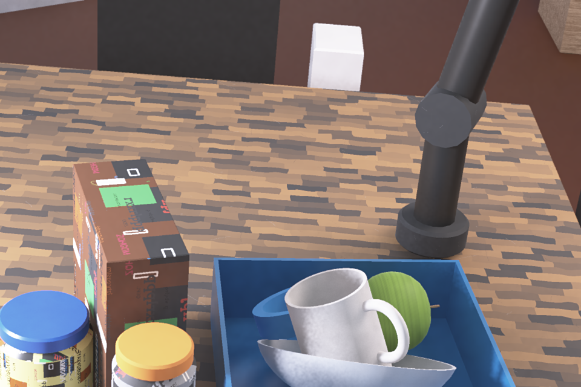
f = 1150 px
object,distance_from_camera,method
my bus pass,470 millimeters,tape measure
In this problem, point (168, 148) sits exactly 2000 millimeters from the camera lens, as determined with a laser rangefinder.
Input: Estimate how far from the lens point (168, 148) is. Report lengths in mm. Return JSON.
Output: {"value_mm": 2000}
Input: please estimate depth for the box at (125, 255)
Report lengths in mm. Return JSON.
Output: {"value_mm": 1190}
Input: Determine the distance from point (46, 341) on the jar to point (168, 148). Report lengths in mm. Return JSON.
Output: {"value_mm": 820}
